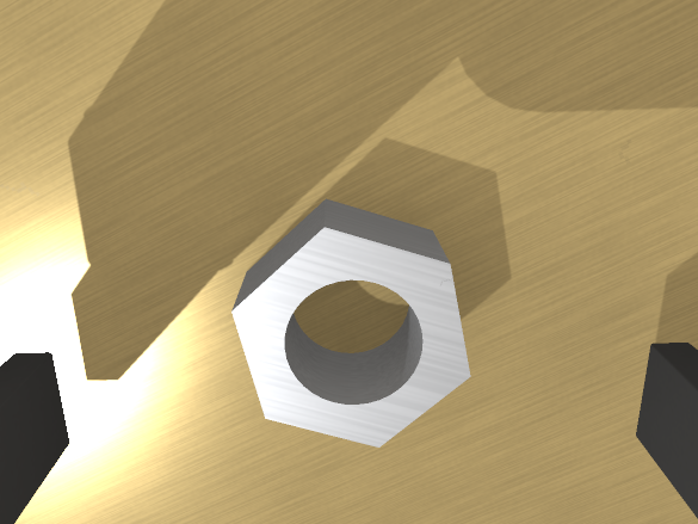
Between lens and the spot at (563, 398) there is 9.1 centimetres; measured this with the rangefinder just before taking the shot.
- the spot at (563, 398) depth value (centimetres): 9.1
